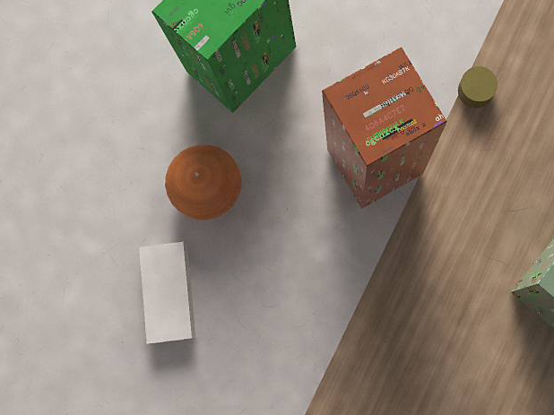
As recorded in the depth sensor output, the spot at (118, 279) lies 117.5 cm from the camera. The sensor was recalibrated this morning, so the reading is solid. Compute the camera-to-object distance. Depth: 117.5 cm.
